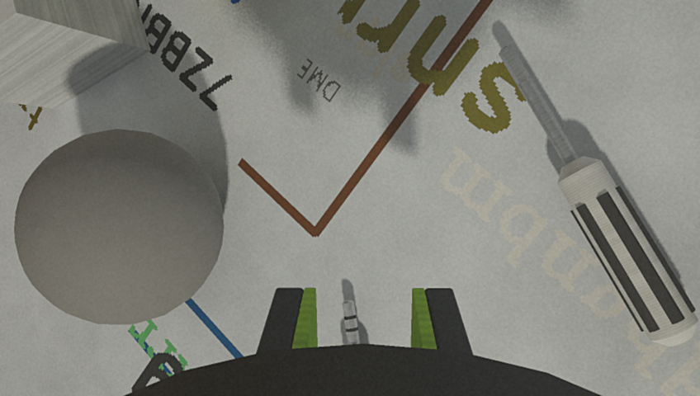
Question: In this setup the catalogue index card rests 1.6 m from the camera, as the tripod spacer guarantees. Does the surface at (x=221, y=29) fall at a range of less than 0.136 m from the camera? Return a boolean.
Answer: False

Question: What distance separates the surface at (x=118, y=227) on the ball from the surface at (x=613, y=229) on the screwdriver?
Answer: About 0.118 m

